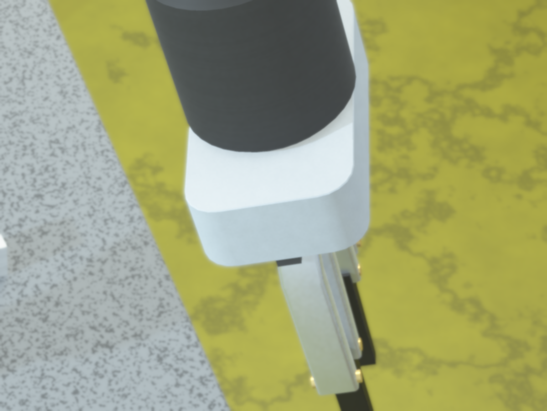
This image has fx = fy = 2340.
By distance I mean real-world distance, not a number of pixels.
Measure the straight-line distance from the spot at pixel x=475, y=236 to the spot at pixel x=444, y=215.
0.04 m.
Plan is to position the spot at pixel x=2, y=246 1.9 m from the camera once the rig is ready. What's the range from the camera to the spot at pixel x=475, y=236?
2.43 m.
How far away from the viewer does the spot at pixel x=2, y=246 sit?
1.31 m.
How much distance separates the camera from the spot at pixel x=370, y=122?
2.55 m.
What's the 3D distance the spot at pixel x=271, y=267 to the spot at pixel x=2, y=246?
1.09 m.
